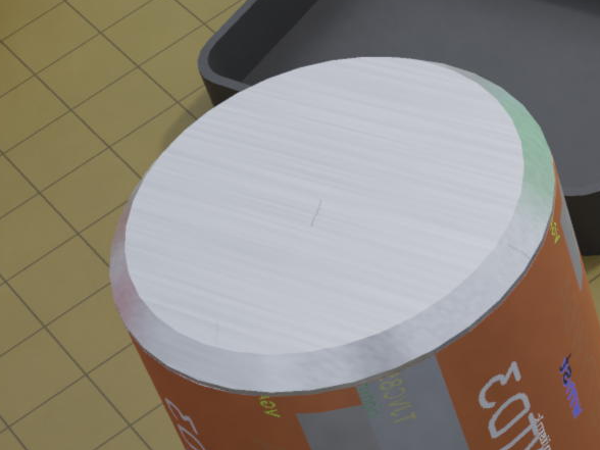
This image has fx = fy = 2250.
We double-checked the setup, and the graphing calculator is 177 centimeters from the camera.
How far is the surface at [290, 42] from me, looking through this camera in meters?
Around 0.563 metres.
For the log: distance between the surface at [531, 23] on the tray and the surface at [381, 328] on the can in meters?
Roughly 0.22 metres in a straight line.
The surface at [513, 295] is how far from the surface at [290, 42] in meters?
I get 0.231 metres.
